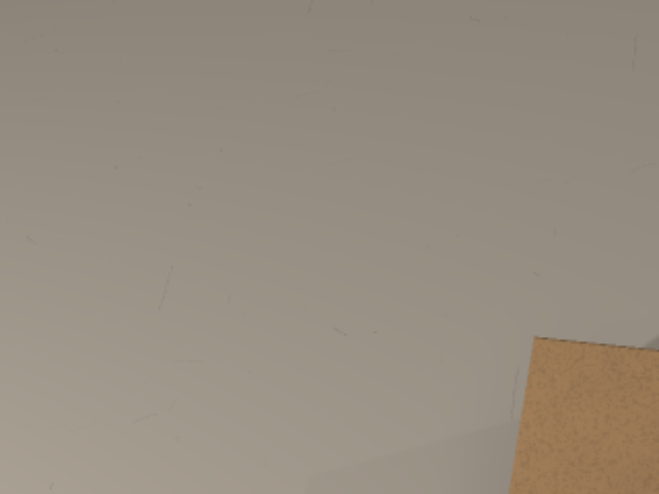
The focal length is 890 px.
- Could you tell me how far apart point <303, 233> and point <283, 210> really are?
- 1.5 cm
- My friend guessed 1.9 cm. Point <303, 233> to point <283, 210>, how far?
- 1.5 cm
